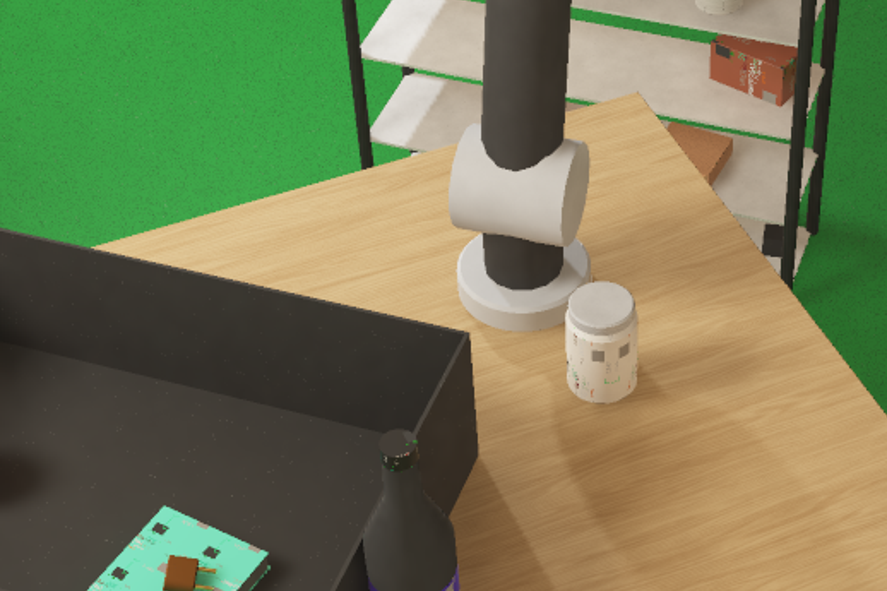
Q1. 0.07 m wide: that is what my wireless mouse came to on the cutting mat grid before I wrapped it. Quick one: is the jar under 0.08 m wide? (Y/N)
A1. Y

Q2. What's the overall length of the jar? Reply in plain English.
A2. The true length of the jar, not its pixel size, is 0.12 m.

